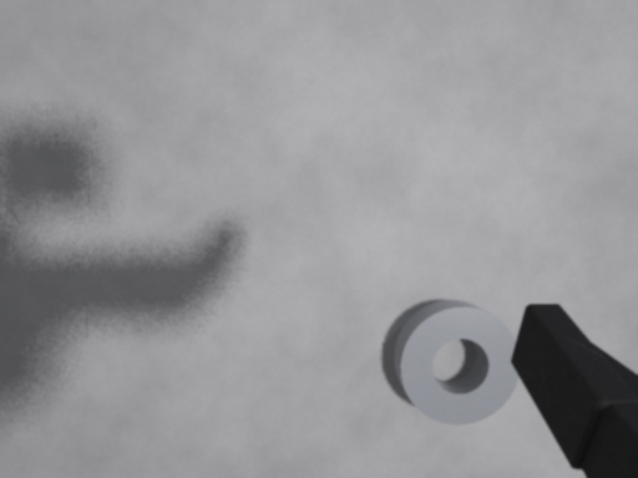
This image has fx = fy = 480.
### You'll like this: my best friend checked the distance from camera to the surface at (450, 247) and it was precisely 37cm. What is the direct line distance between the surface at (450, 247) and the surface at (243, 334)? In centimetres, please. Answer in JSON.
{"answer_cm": 17.4}

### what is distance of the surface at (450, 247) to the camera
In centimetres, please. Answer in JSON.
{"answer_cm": 37}

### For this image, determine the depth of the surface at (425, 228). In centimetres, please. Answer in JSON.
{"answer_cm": 36.8}

